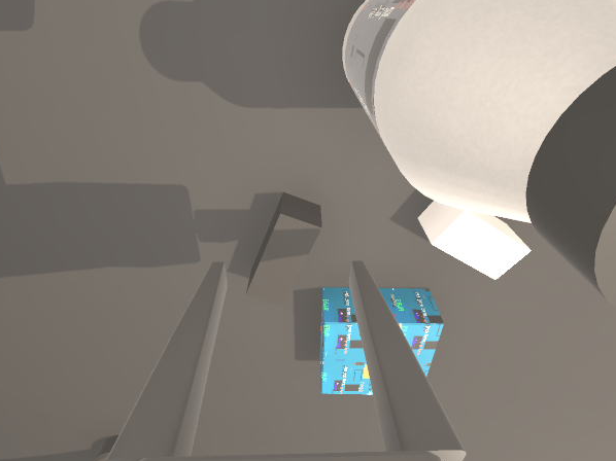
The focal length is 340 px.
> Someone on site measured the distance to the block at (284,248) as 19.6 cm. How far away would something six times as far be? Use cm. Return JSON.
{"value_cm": 117.6}
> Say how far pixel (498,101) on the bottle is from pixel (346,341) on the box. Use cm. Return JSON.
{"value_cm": 20.1}
